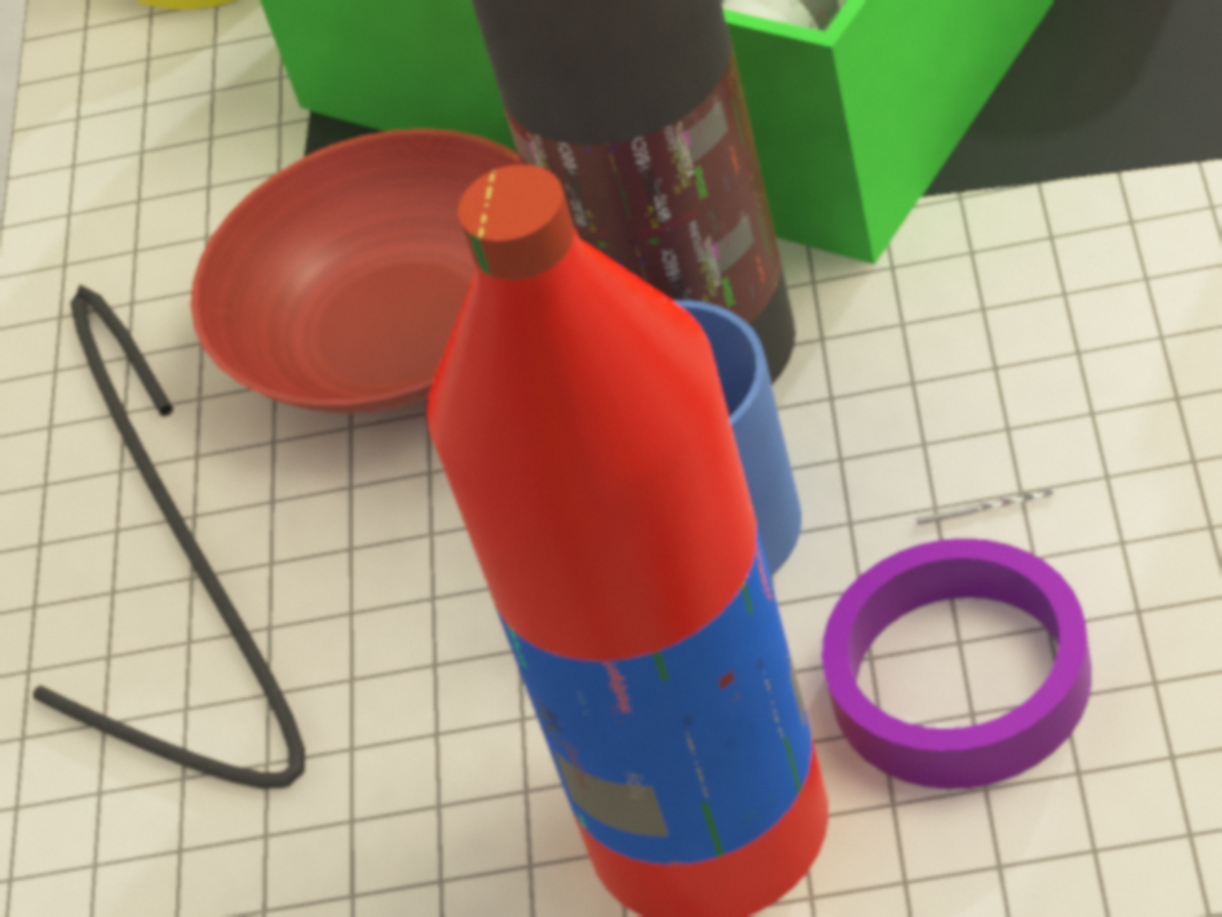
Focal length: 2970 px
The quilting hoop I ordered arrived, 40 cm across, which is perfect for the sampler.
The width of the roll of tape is 9 cm.
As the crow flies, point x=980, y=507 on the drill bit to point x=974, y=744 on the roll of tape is 13 cm.
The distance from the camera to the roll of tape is 103 cm.
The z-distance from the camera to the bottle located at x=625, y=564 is 89 cm.
